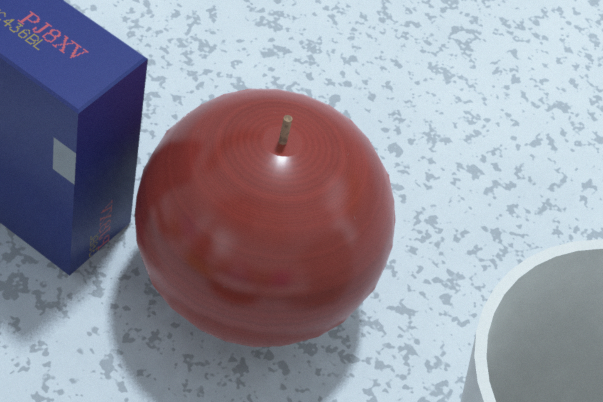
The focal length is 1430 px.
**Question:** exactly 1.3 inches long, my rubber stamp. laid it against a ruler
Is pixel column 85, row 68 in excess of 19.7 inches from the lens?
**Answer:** no

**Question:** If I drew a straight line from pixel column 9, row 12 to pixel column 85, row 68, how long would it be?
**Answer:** approximately 1.2 inches

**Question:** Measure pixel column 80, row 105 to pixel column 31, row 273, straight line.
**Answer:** approximately 3.2 inches

